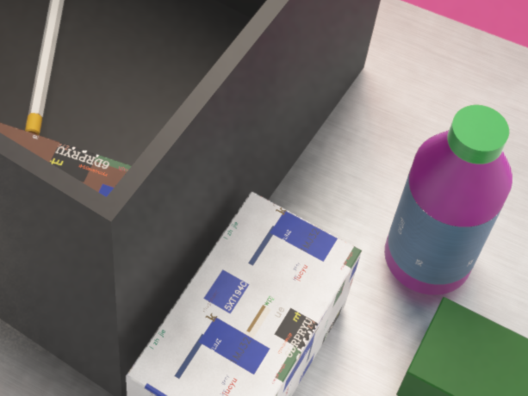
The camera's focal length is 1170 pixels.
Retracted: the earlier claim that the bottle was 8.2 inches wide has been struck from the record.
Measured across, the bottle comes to 2.1 inches.
